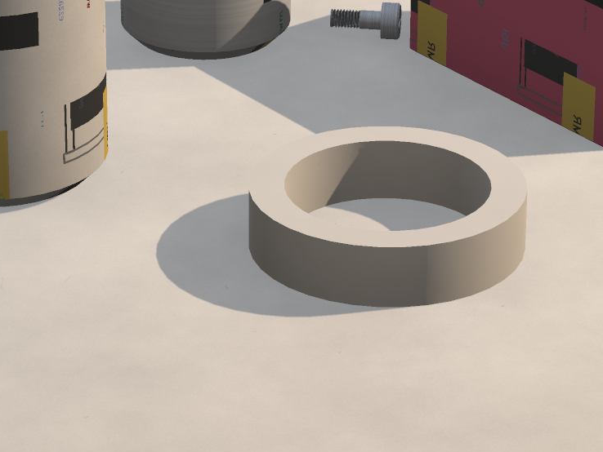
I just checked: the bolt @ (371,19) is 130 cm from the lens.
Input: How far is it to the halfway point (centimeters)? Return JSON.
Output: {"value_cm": 65}
